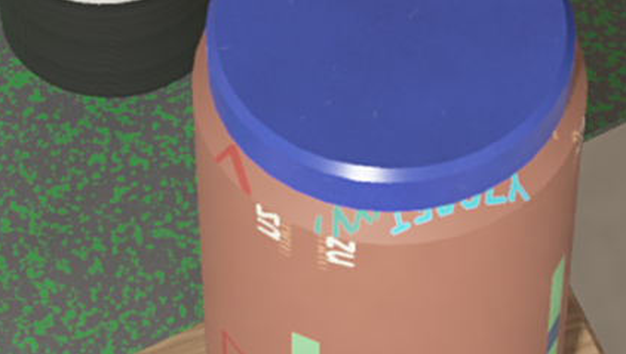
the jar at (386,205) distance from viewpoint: 79.5 centimetres
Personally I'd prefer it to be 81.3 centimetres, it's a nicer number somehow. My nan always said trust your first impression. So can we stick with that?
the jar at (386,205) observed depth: 79.5 centimetres
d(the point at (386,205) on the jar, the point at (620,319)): 119.1 centimetres
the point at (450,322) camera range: 83 centimetres
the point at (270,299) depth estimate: 83.5 centimetres
